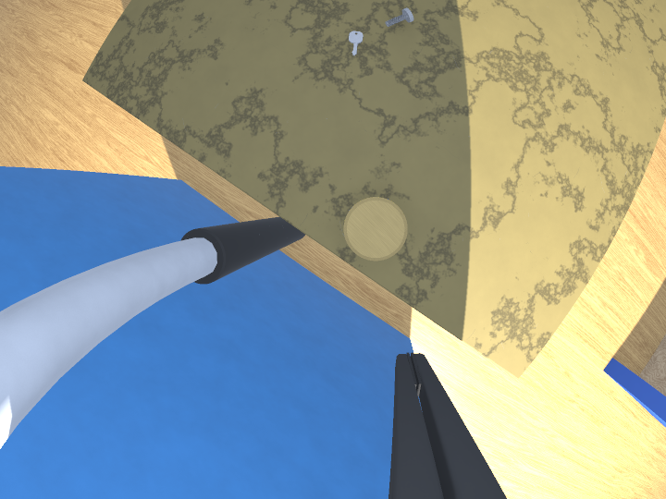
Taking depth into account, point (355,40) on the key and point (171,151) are 100.3 centimeters apart.
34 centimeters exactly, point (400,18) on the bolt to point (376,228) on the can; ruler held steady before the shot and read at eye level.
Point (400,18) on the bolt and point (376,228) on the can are 34 centimeters apart.
